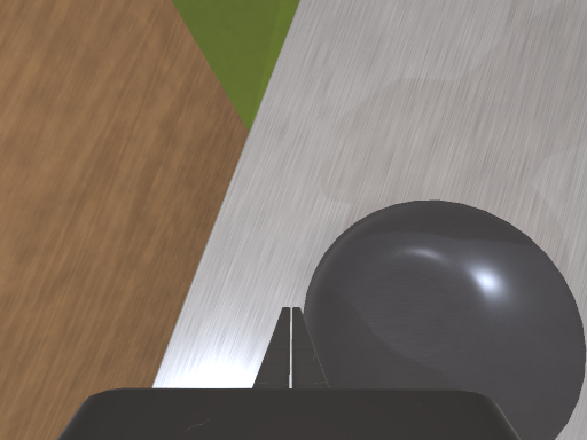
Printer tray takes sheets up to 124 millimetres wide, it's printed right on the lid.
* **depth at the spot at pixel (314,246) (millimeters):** 213
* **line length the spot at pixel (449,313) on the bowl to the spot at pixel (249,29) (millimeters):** 1297
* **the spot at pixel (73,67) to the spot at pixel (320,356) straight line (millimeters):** 504
